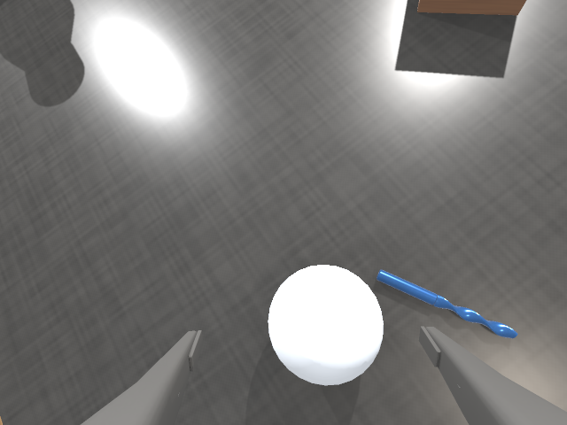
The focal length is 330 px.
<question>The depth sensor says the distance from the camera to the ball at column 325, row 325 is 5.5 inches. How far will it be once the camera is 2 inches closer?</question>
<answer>That comes to 3.5 inches.</answer>
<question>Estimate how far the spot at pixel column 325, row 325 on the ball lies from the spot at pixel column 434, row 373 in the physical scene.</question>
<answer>It comes to 3.3 inches.</answer>
